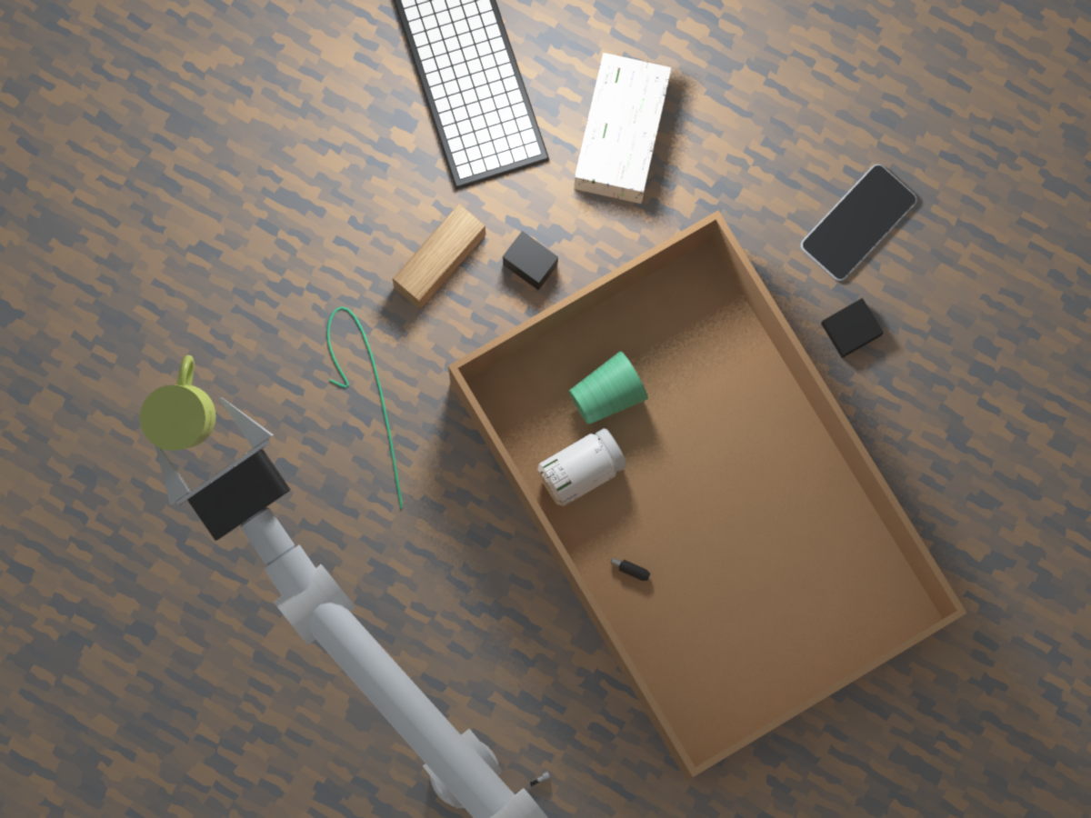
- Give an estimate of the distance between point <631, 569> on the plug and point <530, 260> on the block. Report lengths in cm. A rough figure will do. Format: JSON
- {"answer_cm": 42}
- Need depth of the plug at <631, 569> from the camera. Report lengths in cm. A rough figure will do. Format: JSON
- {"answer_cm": 354}
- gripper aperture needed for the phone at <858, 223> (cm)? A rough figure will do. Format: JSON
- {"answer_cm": 8}
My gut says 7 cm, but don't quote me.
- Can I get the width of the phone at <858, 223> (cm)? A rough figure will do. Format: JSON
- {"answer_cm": 8}
